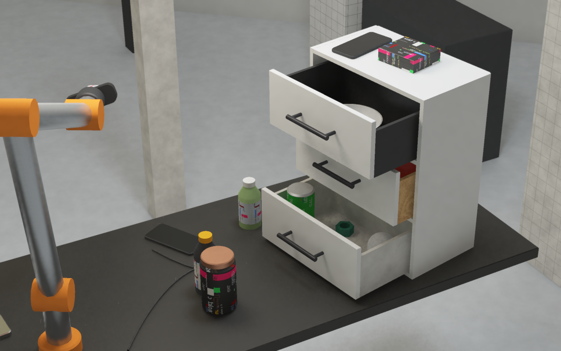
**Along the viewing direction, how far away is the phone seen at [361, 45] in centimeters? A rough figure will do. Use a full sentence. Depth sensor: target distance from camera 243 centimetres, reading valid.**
Seen from the camera, the phone seen at [361, 45] lies at a depth of 243 centimetres.

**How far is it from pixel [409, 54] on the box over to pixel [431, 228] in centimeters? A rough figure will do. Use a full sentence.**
The distance from pixel [409, 54] on the box to pixel [431, 228] is 40 centimetres.

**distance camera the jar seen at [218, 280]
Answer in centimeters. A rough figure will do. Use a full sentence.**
The range from the camera to the jar seen at [218, 280] is 226 centimetres.

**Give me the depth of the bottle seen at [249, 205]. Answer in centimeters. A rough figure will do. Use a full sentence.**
Measured from the camera, the bottle seen at [249, 205] is 258 centimetres away.

